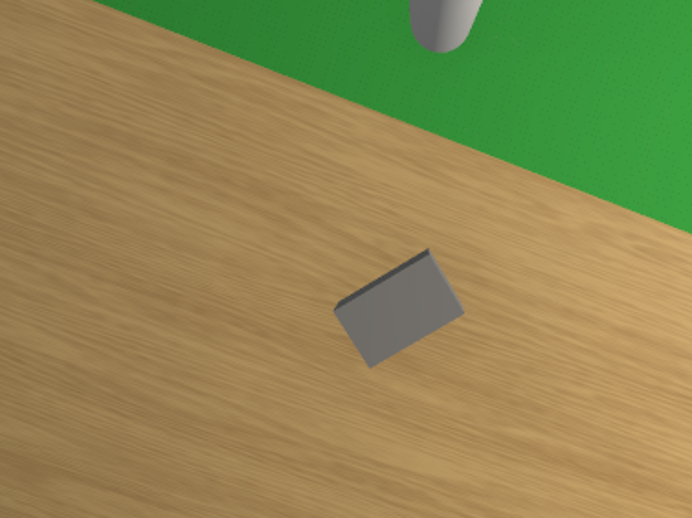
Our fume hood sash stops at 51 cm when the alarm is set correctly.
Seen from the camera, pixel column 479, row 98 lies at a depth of 108.2 cm.
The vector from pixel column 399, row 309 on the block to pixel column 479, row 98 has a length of 76.2 cm.
